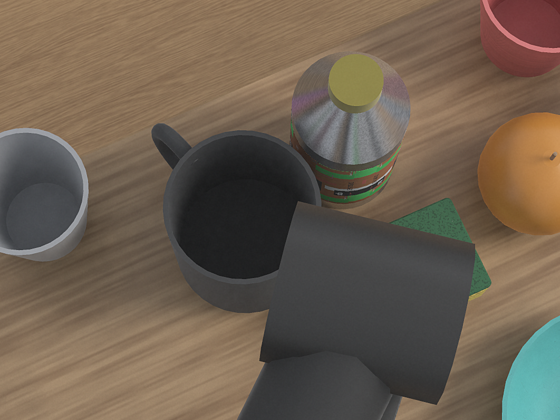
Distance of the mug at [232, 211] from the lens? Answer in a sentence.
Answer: The camera is 84 centimetres from the mug at [232, 211].
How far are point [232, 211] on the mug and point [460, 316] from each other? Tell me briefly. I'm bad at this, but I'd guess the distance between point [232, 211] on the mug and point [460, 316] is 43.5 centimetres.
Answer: approx 43.3 centimetres
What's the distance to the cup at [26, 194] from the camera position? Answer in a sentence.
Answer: It's 84.1 centimetres away.
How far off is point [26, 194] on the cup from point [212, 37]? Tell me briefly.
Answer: About 90.7 centimetres apart.
